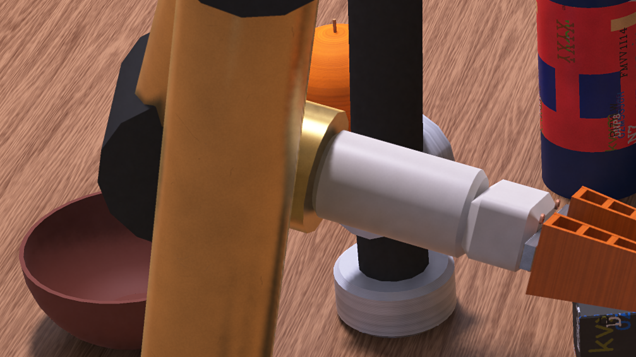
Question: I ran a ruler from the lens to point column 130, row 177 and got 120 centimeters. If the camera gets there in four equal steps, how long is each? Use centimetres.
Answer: 30 centimeters.

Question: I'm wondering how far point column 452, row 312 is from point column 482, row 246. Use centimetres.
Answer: 49.8 centimeters.

